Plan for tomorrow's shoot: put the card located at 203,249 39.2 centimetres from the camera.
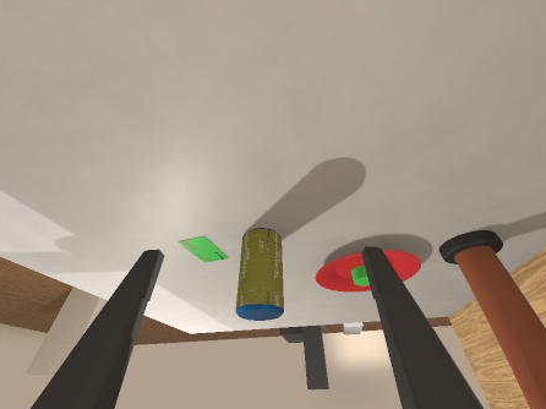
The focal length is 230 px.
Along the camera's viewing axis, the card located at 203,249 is 41.8 centimetres out.
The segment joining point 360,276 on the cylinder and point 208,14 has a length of 46.5 centimetres.
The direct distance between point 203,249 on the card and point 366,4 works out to 39.1 centimetres.
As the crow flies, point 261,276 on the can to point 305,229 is 10.7 centimetres.
